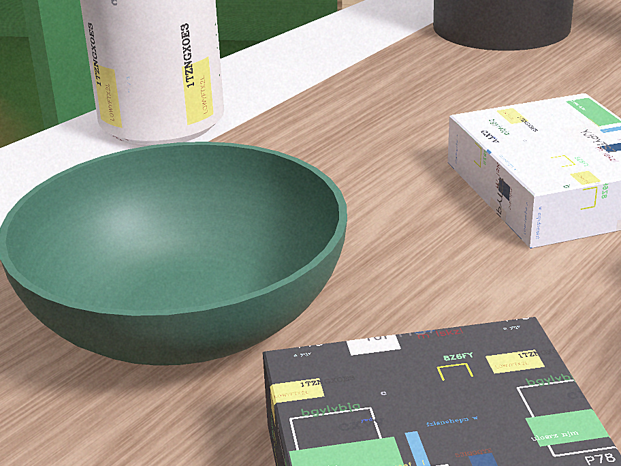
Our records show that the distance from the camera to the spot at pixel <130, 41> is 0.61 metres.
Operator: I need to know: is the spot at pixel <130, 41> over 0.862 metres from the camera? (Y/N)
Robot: N
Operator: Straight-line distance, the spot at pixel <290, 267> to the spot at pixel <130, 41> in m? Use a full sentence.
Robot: A string stretched from the spot at pixel <290, 267> to the spot at pixel <130, 41> would measure 0.192 metres.
